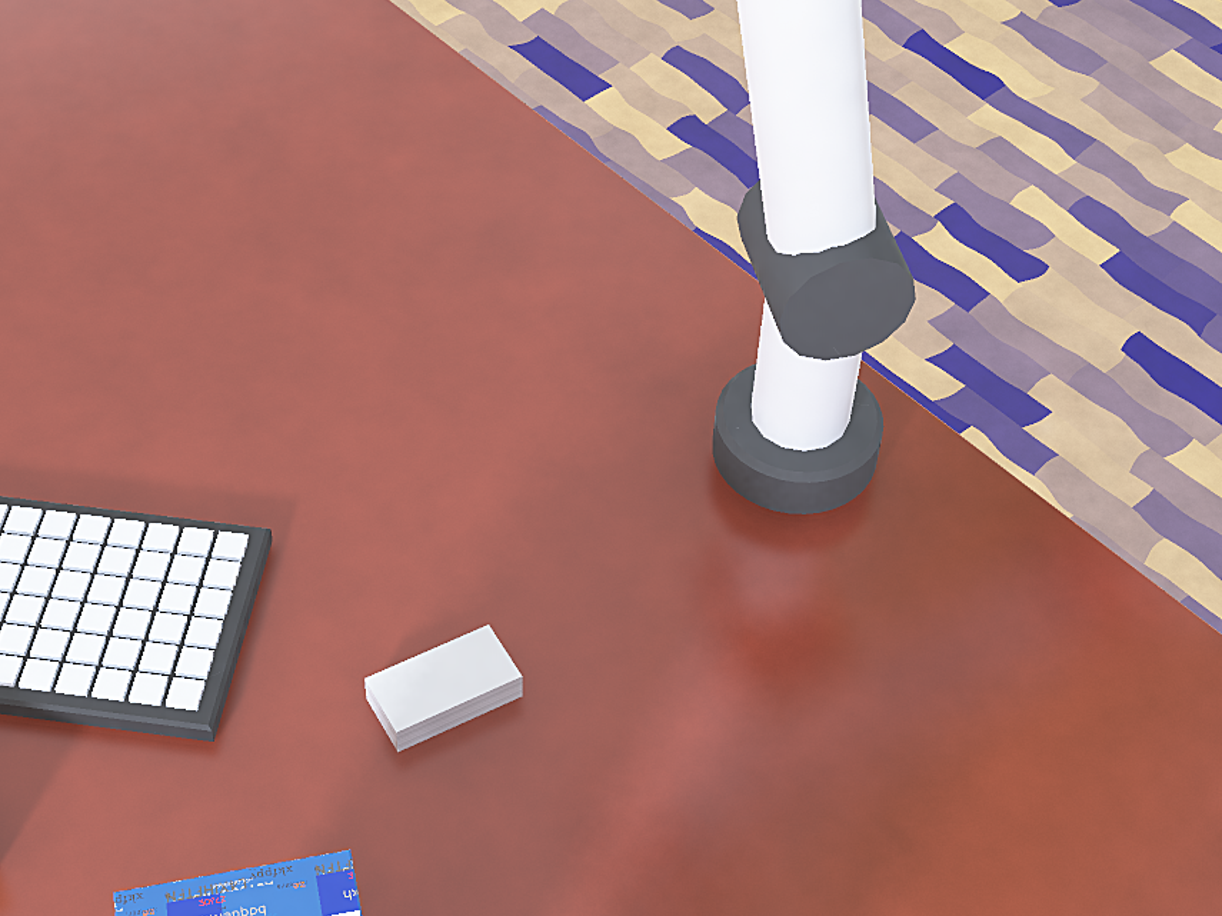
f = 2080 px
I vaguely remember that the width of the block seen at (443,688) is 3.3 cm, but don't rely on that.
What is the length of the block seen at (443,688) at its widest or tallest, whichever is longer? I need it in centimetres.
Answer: 7.4 cm
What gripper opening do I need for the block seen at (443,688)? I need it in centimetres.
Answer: 4.1 cm
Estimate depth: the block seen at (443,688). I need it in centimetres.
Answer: 104.6 cm
